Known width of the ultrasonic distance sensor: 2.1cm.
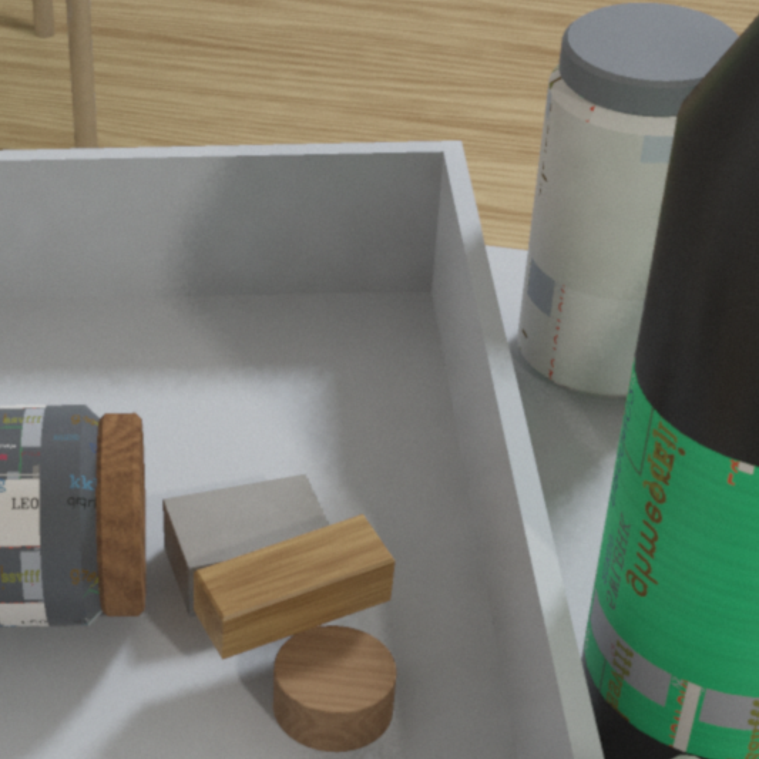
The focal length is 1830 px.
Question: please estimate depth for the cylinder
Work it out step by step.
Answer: Actual size: about 4.1 cm
Endpoints: (274, 688), (395, 688)
Apparent size = 395 - 274 = 121 px
Depth = focal length * actual size / apparent size = 1830 * 4.1 / 121 = 62.0 cm
